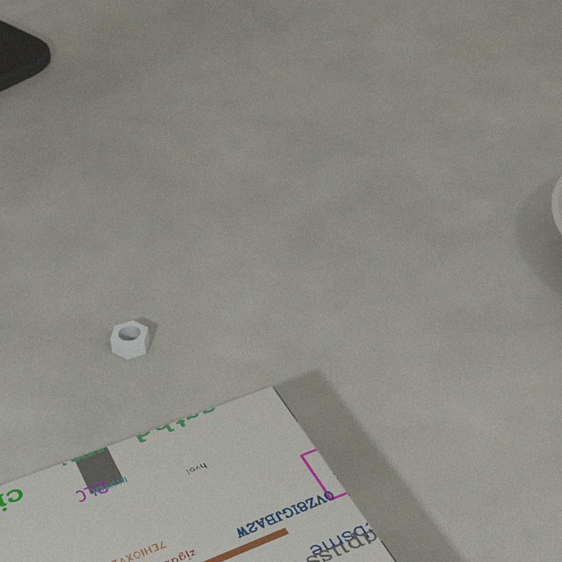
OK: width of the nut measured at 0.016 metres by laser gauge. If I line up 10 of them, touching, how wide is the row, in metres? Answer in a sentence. That would be 0.16 metres.
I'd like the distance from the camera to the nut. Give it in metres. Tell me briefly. Depth: 0.501 metres.
